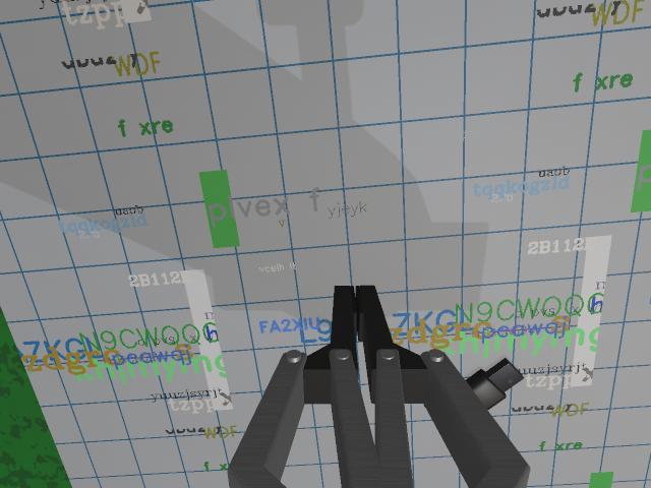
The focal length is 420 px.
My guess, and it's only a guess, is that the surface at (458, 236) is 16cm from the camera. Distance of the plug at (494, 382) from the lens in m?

About 0.198m.

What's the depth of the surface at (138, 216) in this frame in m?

About 0.18m.

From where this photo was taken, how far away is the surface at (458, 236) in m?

About 0.181m.

